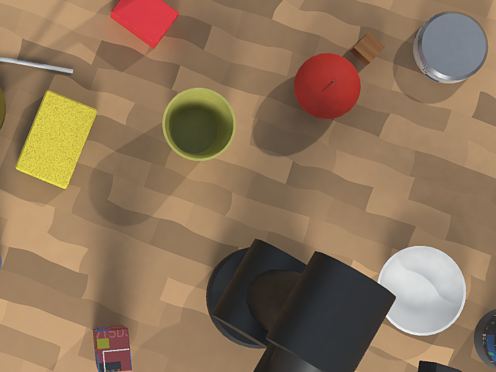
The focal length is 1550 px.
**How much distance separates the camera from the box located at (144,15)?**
1.86 m from the camera.

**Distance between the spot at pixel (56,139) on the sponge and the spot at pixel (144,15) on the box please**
roughly 0.18 m

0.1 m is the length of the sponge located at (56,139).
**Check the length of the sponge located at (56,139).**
0.1 m, going by the figure you gave.

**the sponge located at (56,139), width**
0.07 m

